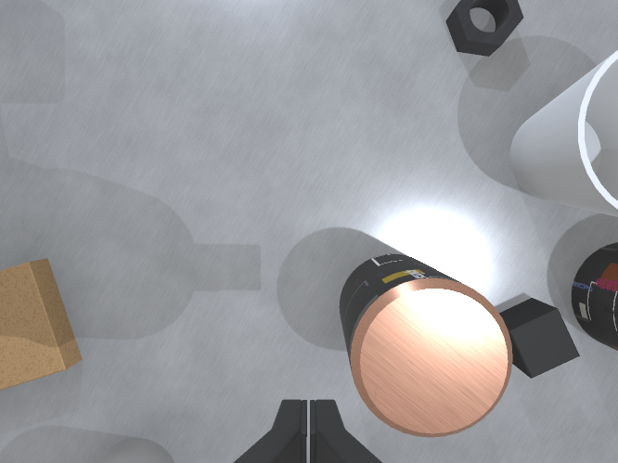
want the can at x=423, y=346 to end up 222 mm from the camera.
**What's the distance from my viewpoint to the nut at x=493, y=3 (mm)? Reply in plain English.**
The nut at x=493, y=3 is at a depth of 276 mm.

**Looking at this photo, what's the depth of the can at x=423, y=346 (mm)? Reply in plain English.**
The can at x=423, y=346 has a depth from the camera of 189 mm.

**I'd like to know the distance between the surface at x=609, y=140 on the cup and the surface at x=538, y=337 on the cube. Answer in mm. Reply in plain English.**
The vector from the surface at x=609, y=140 on the cup to the surface at x=538, y=337 on the cube has a length of 139 mm.

